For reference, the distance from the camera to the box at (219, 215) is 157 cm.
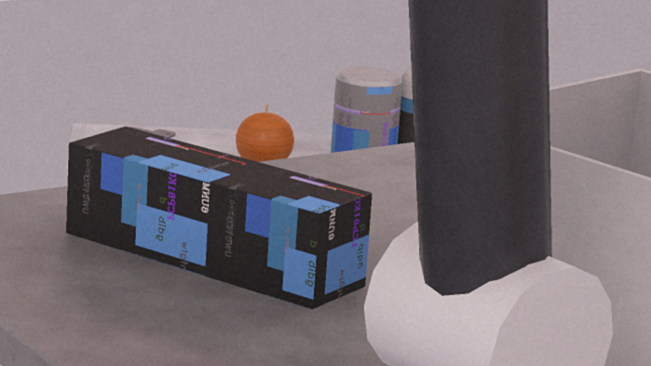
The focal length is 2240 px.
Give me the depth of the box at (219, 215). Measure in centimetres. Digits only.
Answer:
157
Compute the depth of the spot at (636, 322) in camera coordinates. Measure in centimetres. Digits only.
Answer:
130
